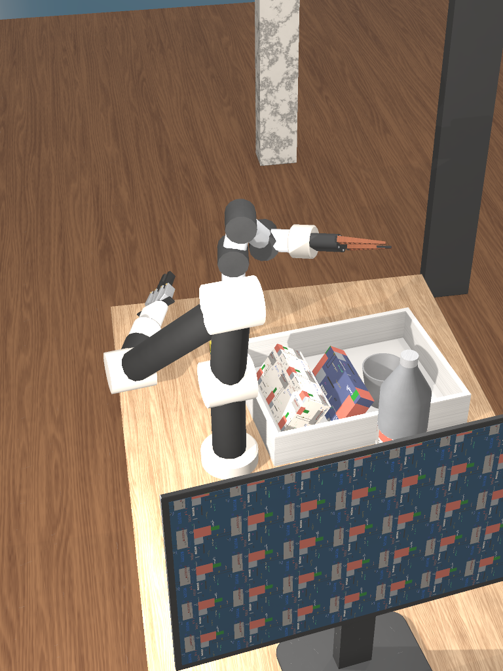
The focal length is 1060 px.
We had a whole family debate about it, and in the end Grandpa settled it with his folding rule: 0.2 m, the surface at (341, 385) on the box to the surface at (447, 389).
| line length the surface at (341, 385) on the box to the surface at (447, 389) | 0.2 m. |
